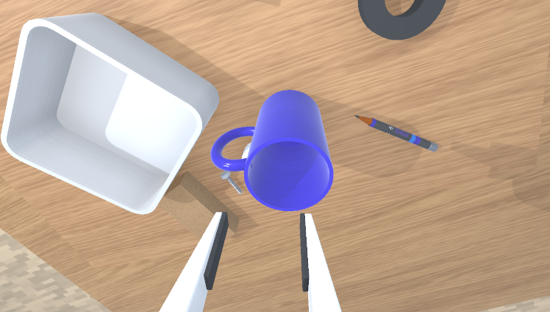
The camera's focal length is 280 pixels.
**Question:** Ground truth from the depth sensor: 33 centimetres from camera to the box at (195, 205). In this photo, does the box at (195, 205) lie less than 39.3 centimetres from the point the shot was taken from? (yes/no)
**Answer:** yes

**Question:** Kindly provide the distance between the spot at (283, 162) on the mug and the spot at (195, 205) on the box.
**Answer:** 12.3 centimetres

